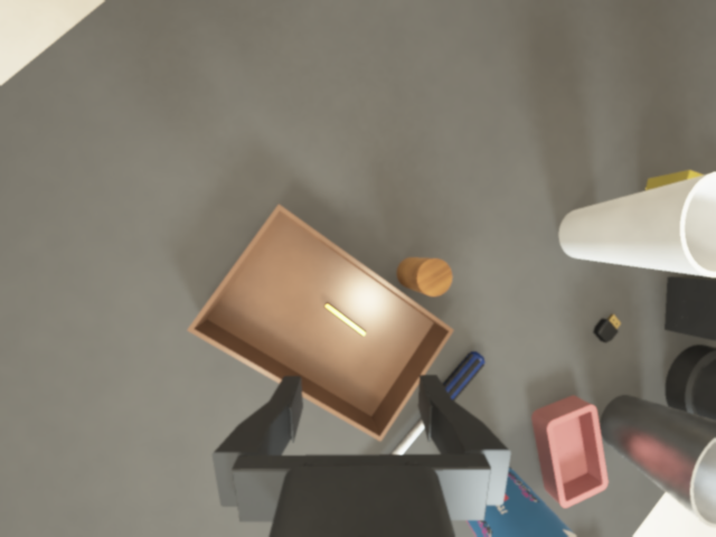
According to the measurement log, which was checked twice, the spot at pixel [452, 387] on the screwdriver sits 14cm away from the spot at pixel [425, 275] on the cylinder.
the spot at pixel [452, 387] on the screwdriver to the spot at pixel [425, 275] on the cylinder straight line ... 14cm.
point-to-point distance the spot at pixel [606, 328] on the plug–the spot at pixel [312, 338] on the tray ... 36cm.
